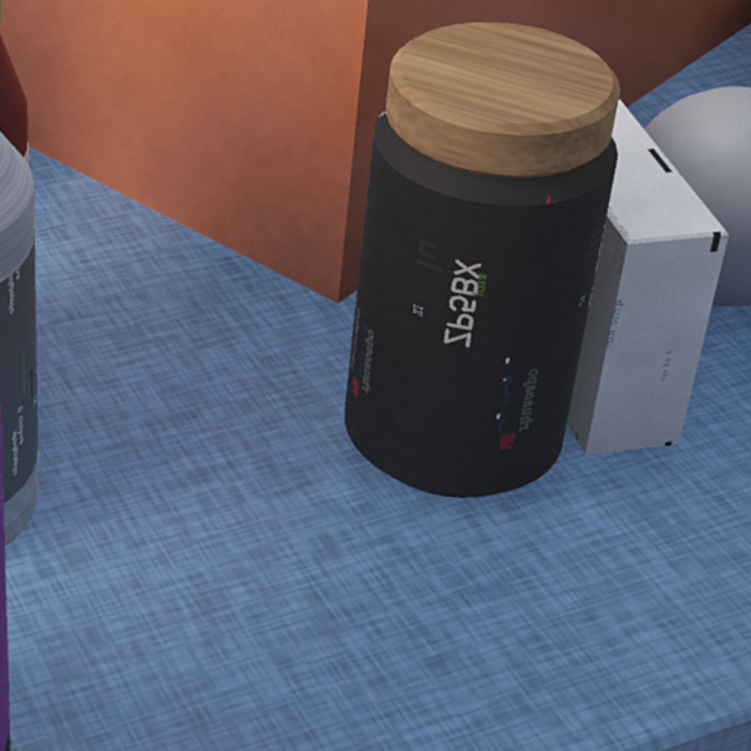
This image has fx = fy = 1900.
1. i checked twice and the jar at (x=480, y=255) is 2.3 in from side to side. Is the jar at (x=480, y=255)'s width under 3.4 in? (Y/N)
Y
